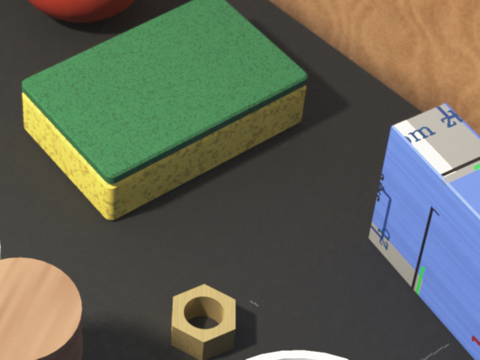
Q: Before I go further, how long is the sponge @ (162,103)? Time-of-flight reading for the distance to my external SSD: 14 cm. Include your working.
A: Depth ~ 68.9 cm
Edges: (52, 158), (272, 42)
Size in pixels = sqrt((272 - 52)**2 + (158 - 42)**2) = 249 px
Focal length ~ 1500 px
Real size = depth * size in pixels / focal length = 68.9 * 249 / 1500 = 11.4 cm
